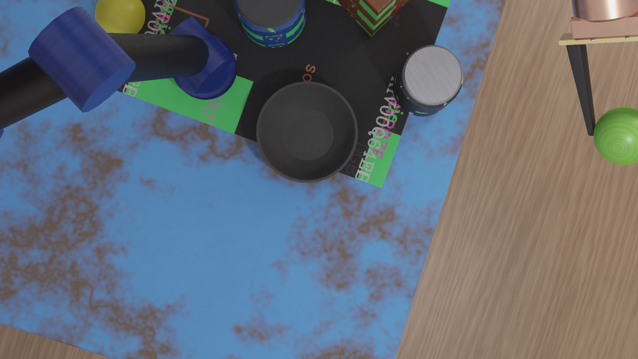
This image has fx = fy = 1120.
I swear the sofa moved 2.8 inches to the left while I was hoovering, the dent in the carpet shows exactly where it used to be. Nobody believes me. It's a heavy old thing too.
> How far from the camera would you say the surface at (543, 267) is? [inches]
80.1 inches
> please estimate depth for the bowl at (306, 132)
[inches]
50.7 inches
